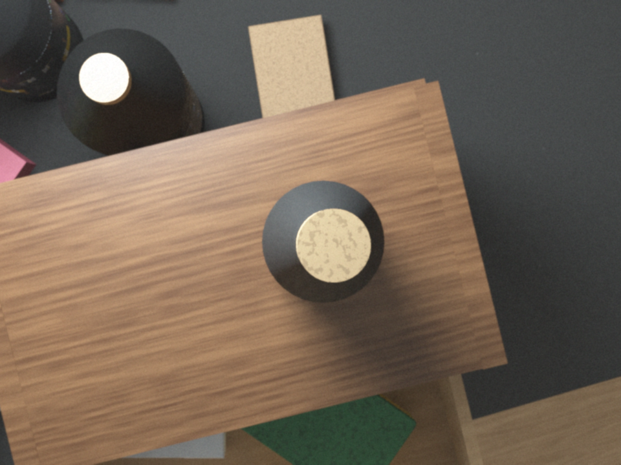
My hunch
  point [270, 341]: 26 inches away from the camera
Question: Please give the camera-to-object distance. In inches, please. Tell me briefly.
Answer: Seen from the camera, point [270, 341] lies at a depth of 27.2 inches.

